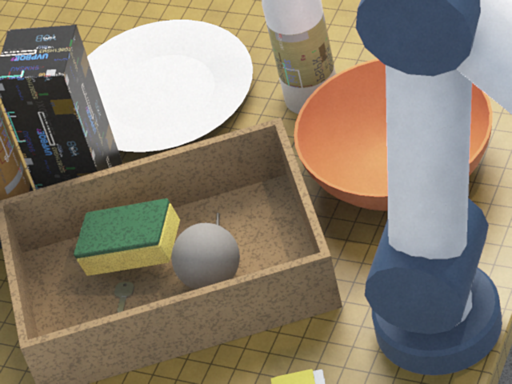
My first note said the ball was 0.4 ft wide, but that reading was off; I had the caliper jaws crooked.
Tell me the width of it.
Somewhere near 0.2 ft.
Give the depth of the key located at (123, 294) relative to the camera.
The camera is 5.9 ft from the key located at (123, 294).
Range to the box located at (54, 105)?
It's about 5.8 ft away.
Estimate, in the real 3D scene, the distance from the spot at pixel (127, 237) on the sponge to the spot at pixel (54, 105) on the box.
Just about 0.5 ft.
